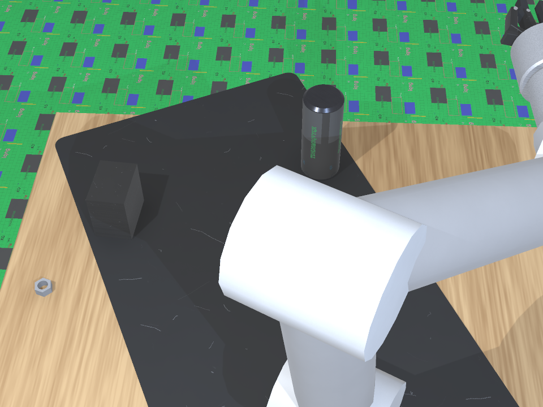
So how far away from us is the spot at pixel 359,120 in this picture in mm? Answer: 2453
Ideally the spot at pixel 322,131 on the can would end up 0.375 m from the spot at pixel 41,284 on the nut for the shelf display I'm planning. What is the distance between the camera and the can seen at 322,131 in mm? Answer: 1069
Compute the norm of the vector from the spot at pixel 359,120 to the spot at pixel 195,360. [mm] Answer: 1584
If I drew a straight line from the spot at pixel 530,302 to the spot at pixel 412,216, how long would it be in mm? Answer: 512
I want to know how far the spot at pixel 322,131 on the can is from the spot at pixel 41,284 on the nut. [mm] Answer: 401
